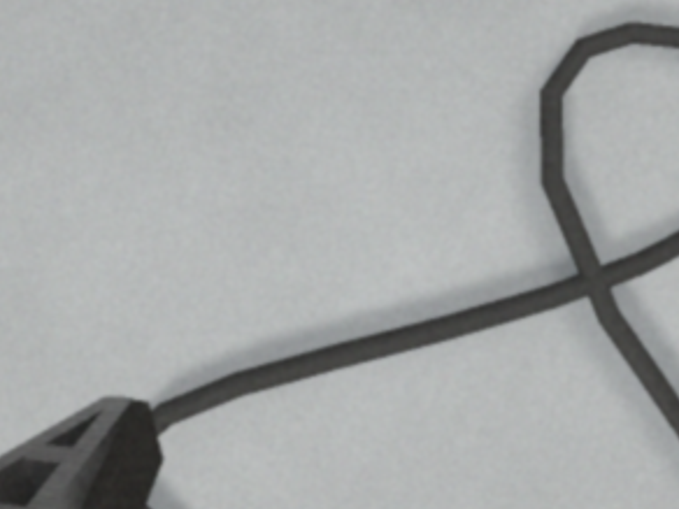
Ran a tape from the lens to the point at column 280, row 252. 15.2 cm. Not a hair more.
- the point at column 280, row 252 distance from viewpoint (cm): 15.2
